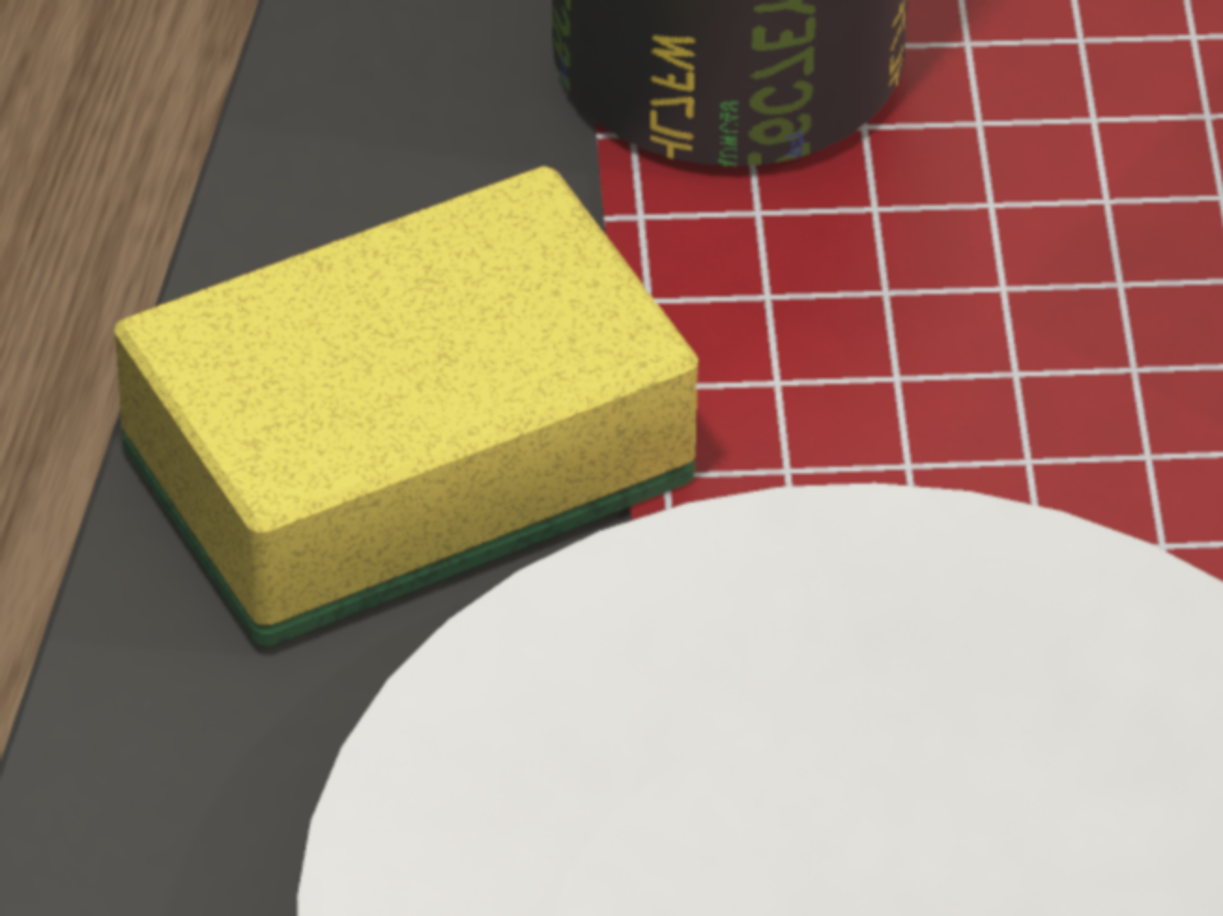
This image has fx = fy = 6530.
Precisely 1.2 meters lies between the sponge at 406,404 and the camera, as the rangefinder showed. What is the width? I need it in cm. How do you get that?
Depth = 120.0 cm (from the question)
Endpoints: (346, 238), (473, 565)
Span in pixels = √((473 - 346)² + (565 - 238)²) = 351 px
Actual span = depth × span in pixels / focal length = 120.0 × 351 / 6530 = 6.5 cm
